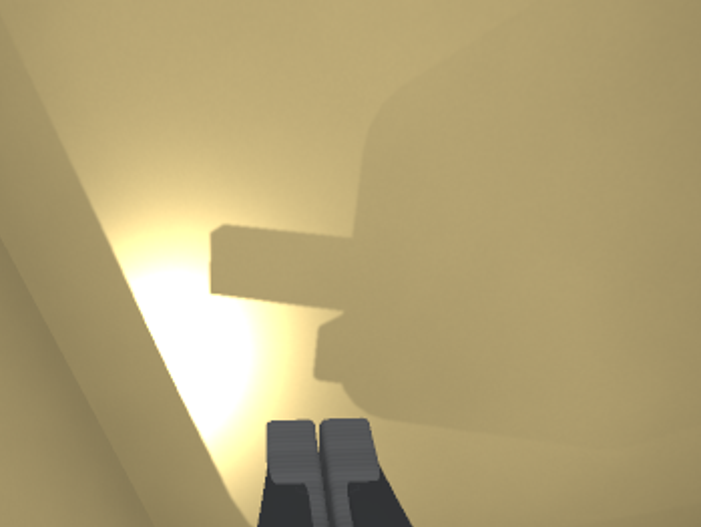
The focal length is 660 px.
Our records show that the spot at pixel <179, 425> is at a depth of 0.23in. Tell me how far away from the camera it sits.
0.23in can't be right. It looks like about 5.3in.
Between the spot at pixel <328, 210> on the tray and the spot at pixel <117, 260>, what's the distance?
Roughly 1.7in.
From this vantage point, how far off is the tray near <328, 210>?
Roughly 4.7in.
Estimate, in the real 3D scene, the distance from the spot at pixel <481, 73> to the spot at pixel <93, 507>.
Roughly 4.2in.
